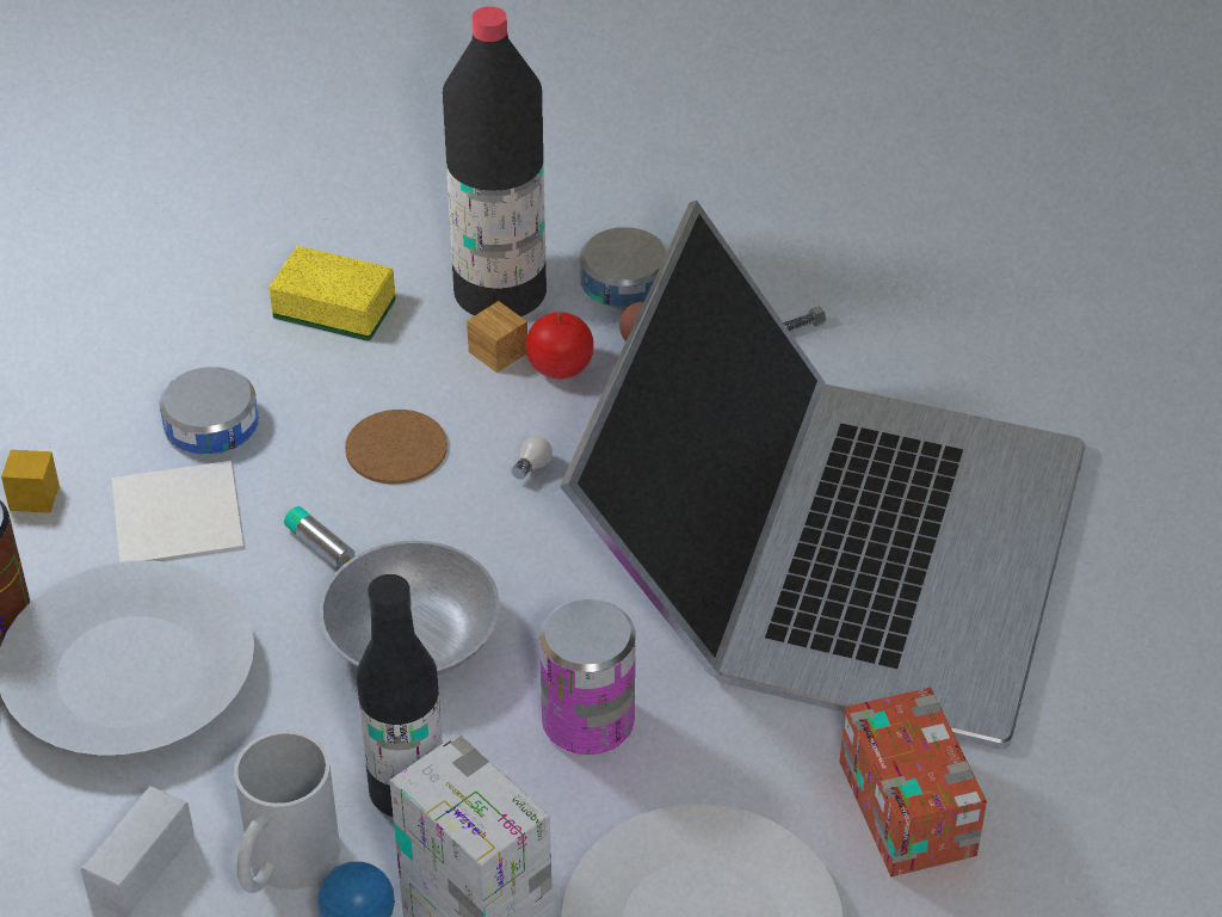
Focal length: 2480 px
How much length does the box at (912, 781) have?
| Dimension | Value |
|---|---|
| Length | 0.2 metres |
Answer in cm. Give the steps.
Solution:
Physical span = 20.0 cm (your figure)
So the length is 20.0 cm.
